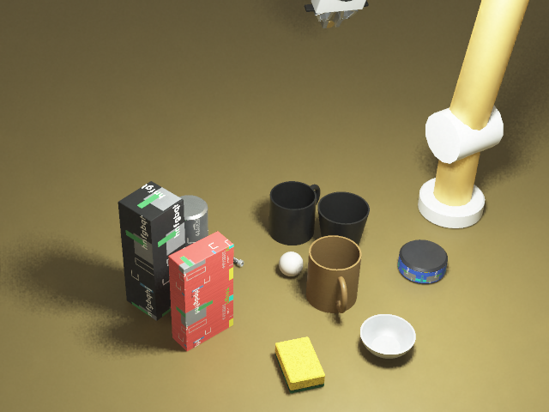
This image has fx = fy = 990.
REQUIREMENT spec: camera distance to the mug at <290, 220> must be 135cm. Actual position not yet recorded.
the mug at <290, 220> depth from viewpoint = 176cm
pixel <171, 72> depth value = 224cm
